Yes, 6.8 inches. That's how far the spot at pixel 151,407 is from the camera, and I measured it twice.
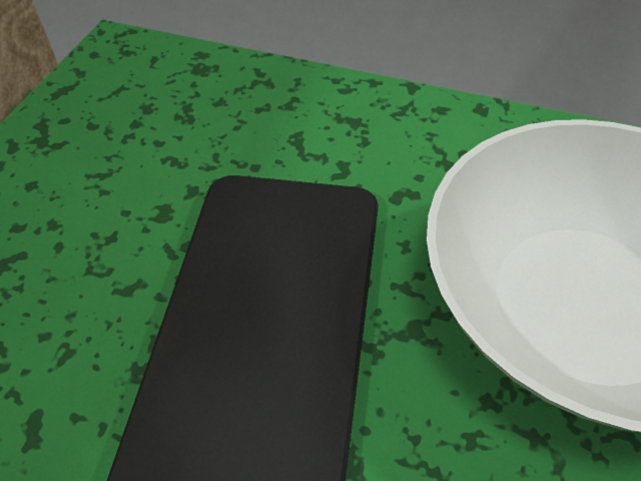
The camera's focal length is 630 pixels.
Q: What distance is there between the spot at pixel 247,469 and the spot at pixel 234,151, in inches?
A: It comes to 4.9 inches.
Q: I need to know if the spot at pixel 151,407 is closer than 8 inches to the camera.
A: Yes
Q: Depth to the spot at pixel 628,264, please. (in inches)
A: The camera is 8 inches from the spot at pixel 628,264.
